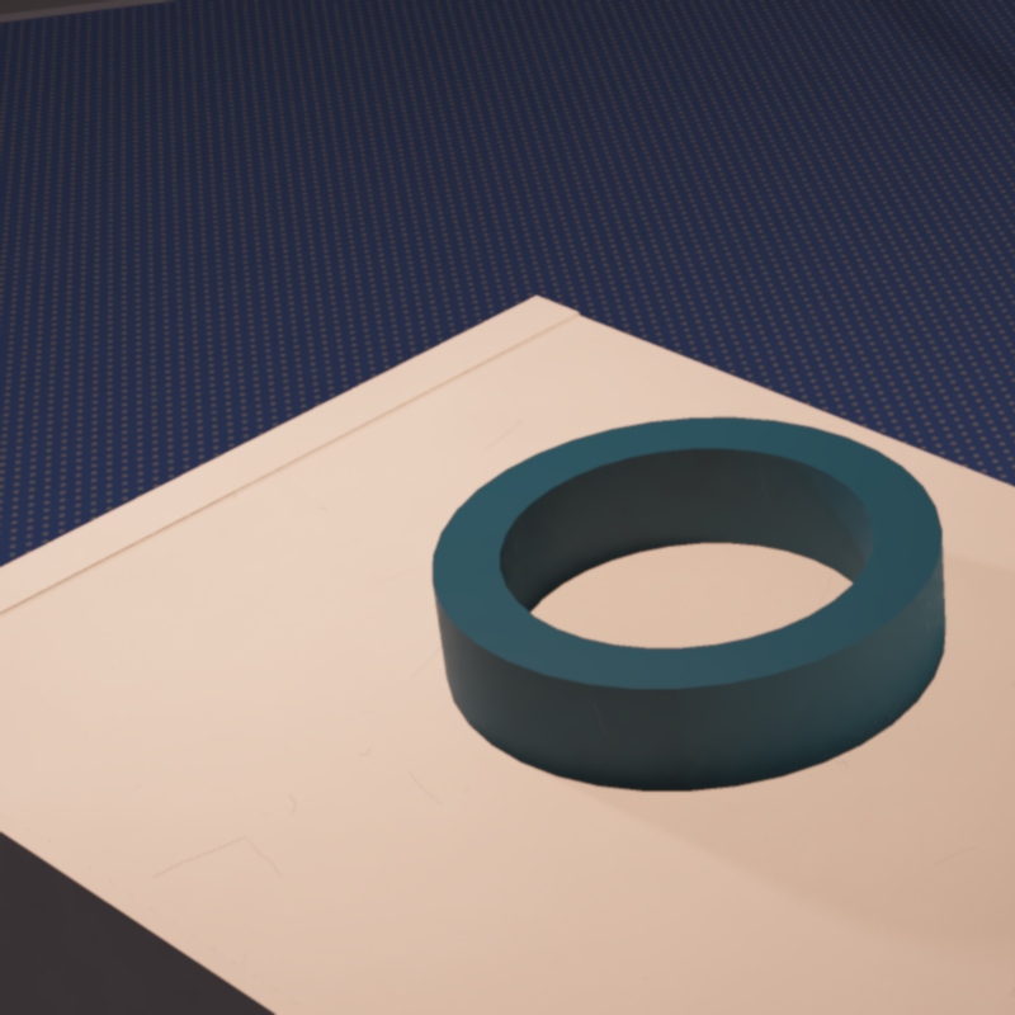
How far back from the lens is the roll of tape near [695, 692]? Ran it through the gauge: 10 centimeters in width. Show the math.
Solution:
Real size ≈ 10.0 cm (given)
Edges: (439, 628), (943, 580)
Size in the image = √((943 - 439)² + (628 - 580)²) = 506 px
Focal length ≈ 2870 px
Distance = focal length × real size / size in the image = 2870 × 10.0 / 506 = 56.7 cm
